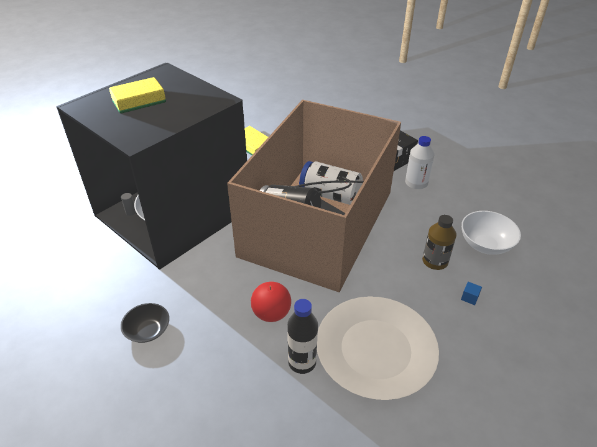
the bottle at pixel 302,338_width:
52 millimeters
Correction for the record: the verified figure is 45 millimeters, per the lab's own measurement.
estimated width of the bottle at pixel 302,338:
45 millimeters
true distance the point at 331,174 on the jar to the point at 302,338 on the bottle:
452 millimeters
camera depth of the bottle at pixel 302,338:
794 millimeters
